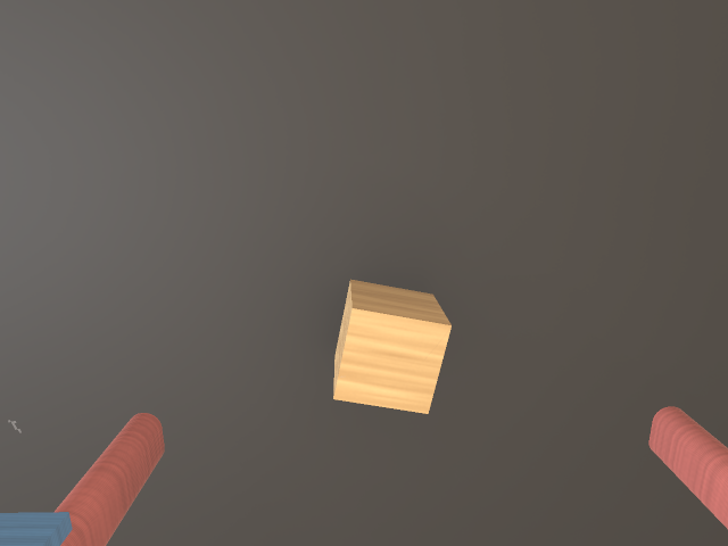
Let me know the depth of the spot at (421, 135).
approximately 0.135 meters
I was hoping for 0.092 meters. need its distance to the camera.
approximately 0.135 meters
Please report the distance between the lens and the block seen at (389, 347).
approximately 0.123 meters
